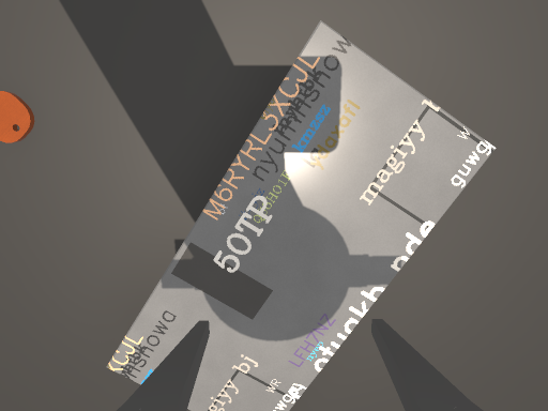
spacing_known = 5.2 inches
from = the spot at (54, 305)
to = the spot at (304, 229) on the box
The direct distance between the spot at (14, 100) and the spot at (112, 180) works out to 2 inches.
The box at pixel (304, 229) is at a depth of 5.3 inches.
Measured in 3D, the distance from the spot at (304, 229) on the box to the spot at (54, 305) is 5.2 inches.
